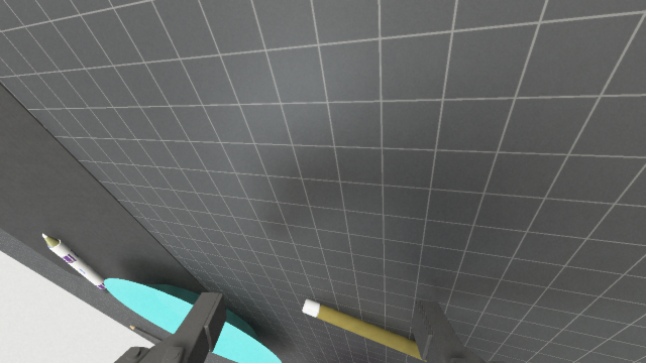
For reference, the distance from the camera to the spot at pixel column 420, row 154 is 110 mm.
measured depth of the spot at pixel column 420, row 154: 110 mm.
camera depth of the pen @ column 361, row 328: 237 mm.
